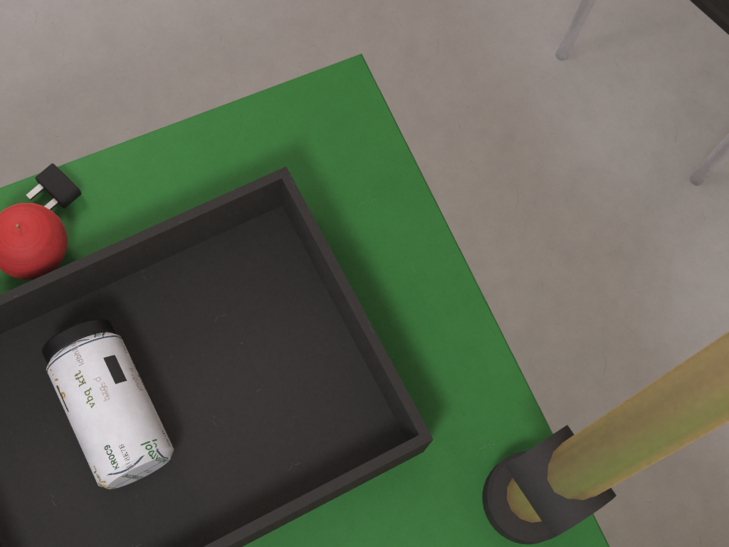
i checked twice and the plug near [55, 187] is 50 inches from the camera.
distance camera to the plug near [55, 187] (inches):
50
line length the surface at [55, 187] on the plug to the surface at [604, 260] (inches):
59.5
